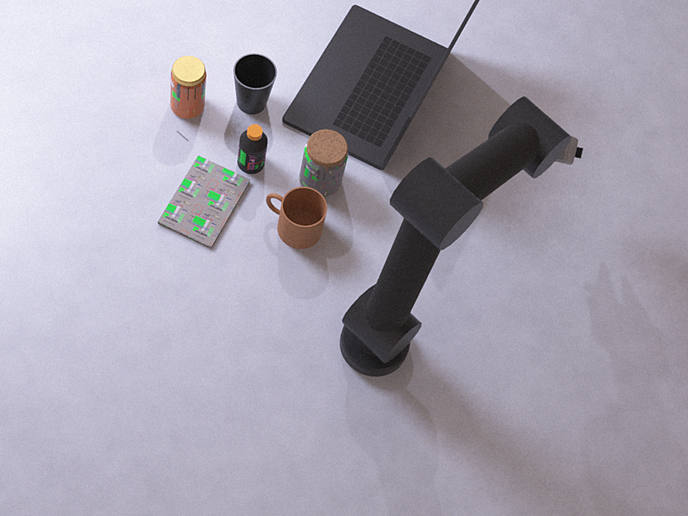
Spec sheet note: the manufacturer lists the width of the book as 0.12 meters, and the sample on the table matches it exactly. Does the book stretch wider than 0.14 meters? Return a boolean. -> False
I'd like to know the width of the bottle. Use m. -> 0.06 meters
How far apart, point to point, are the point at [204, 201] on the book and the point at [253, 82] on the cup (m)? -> 0.3 meters
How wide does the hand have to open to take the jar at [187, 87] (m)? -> 0.07 meters
